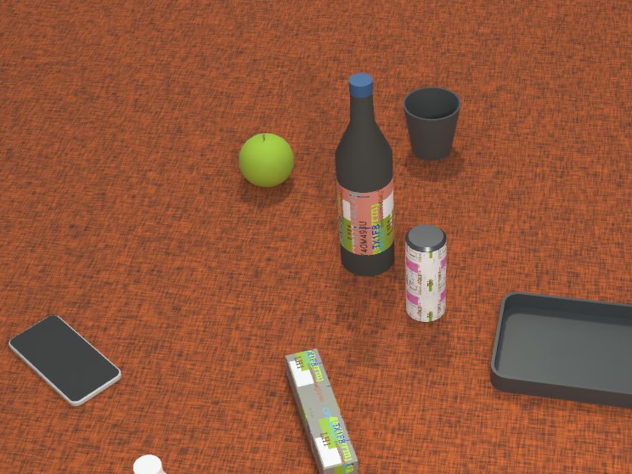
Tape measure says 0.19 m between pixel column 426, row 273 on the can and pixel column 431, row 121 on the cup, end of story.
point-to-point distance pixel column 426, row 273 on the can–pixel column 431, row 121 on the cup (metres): 0.19
